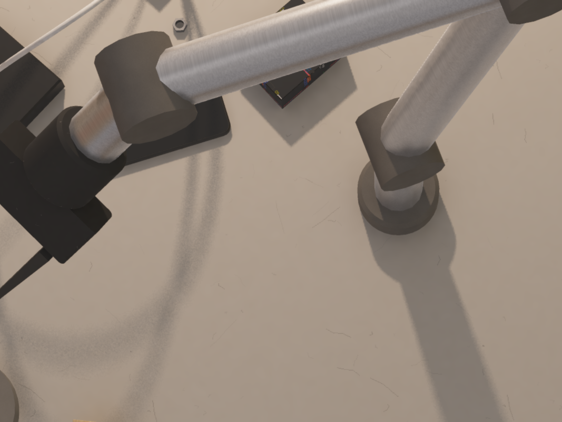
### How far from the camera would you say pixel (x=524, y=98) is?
2 metres

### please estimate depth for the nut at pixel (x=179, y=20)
2.03 metres

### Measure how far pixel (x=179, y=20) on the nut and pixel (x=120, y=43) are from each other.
0.53 metres

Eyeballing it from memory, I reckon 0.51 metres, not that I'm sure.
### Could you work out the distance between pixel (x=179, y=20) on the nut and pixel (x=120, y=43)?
0.53 metres

